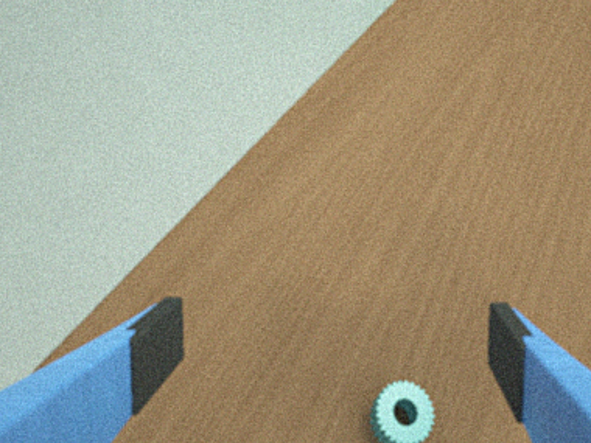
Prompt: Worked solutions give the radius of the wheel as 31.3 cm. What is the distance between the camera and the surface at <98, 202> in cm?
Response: 108.3 centimeters

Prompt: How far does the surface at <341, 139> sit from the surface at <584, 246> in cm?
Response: 18.2 centimeters

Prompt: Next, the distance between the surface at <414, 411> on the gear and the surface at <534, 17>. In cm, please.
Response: 40.8 centimeters

